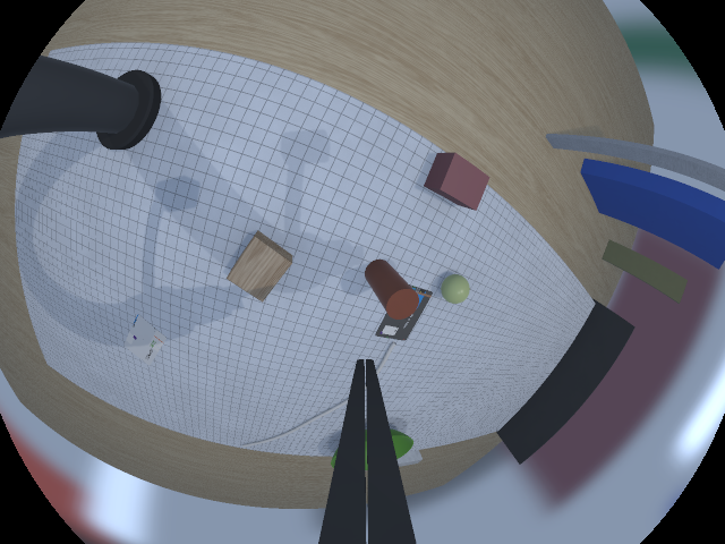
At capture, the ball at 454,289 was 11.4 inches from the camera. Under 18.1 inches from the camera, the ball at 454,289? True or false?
true
